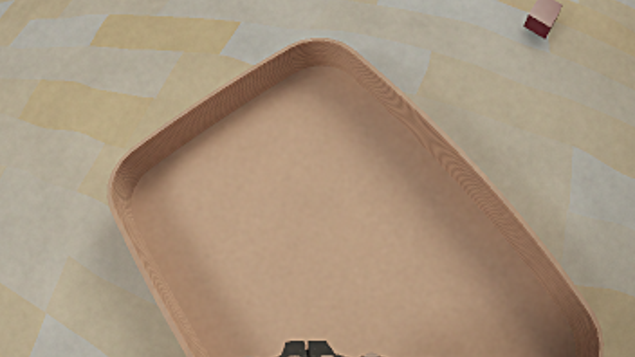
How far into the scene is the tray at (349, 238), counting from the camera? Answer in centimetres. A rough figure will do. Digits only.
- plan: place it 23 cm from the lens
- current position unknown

21

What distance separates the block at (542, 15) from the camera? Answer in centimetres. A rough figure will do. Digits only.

26

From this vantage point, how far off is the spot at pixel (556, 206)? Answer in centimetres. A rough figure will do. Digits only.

21

